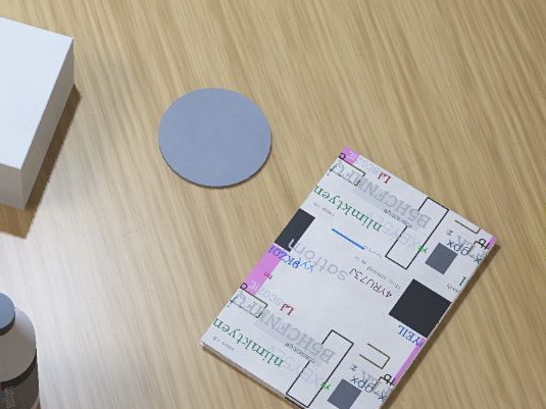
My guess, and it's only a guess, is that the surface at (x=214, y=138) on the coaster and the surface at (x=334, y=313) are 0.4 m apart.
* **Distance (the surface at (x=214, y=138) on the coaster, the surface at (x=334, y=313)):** 0.2 m.
